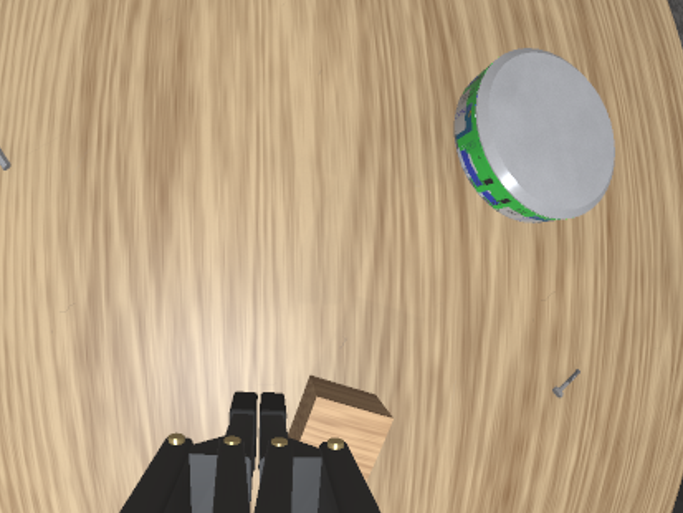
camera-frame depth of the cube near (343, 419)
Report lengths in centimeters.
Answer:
~17.4 cm
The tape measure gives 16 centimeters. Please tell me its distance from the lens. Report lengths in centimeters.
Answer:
16 cm
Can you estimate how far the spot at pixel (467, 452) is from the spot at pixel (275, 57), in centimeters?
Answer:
~21 cm
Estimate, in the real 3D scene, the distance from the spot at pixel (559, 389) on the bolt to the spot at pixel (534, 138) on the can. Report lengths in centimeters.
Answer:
~12.3 cm
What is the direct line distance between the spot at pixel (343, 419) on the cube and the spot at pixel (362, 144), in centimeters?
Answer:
~11.6 cm
